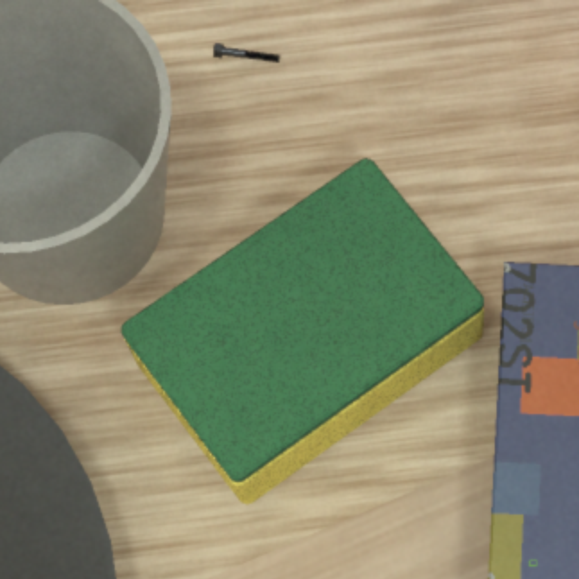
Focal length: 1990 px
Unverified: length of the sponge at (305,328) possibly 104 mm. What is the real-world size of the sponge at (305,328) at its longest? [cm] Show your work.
Distance ~ 61.3 cm
Opposite edges: (180, 418), (433, 236)
Apparent size = sqrt((433 - 180)**2 + (418 - 236)**2) = 312 px
Physical size = distance * apparent size / focal length = 61.3 * 312 / 1990 = 9.6 cm
